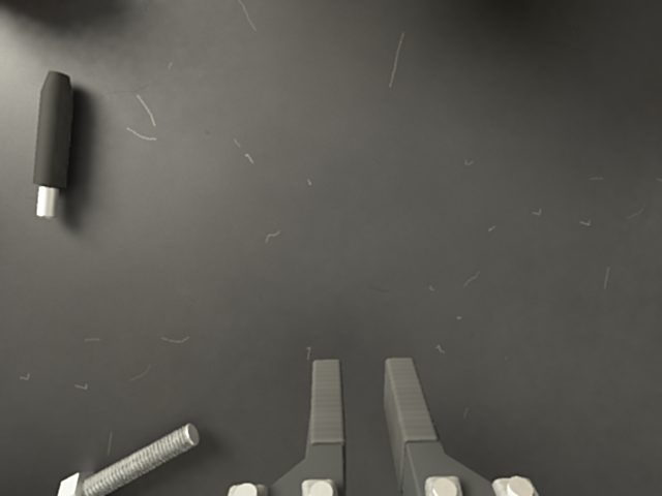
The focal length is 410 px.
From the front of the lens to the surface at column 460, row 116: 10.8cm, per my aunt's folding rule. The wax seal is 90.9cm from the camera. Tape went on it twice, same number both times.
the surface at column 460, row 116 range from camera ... 10.8cm
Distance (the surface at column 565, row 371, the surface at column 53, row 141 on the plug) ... 14.4cm
